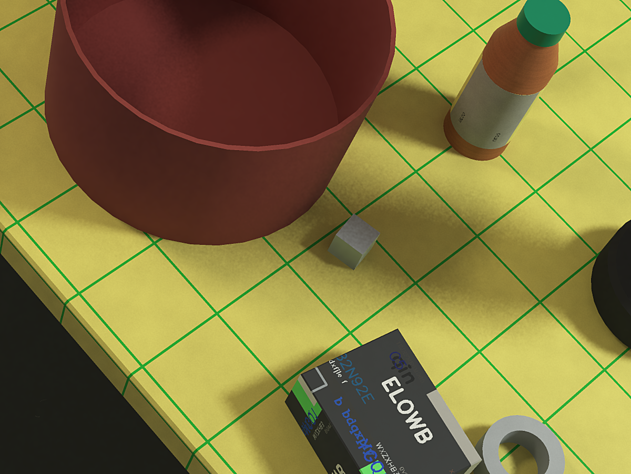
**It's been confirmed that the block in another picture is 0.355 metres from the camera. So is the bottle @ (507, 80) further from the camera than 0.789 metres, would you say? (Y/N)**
Y

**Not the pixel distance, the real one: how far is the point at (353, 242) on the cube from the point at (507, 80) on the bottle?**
0.138 metres

